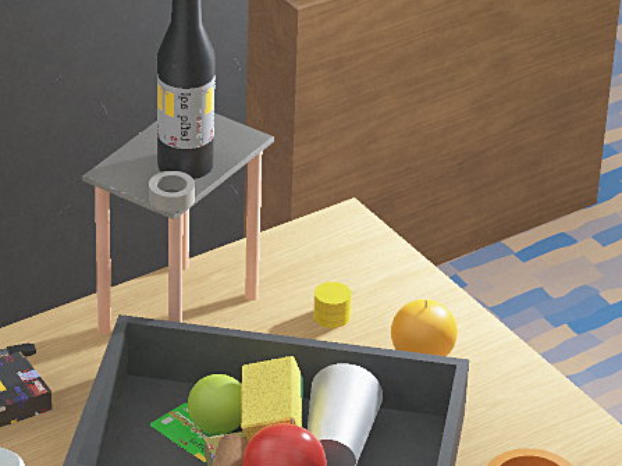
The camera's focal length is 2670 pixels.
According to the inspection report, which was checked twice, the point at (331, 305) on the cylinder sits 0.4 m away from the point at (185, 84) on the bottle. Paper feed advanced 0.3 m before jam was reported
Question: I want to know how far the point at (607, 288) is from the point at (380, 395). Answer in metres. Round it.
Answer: Straight line: 1.8 m.

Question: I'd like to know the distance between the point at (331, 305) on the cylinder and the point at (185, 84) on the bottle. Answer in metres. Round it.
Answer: I get 0.4 m.

